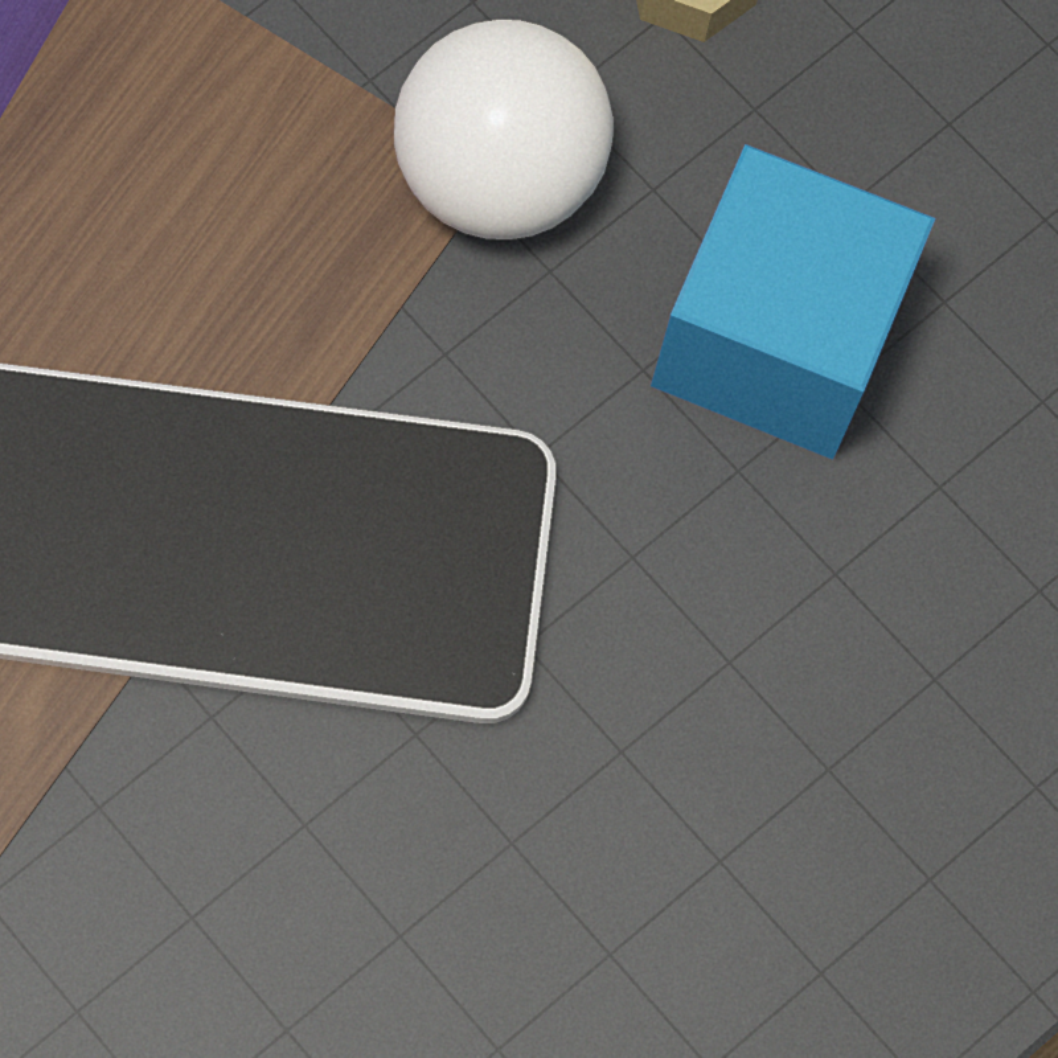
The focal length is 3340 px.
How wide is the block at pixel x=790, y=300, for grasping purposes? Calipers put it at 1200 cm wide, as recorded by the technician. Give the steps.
1200 cm can't be right, so I'll go by the picture.
Depth ≈ 82.7 cm
Edge pixels: (694, 261), (883, 340)
Apparent size = √((883 − 694)² + (340 − 261)²) = 205 px
Physical size = depth × apparent size / focal length = 82.7 × 205 / 3340 = 5.1 cm
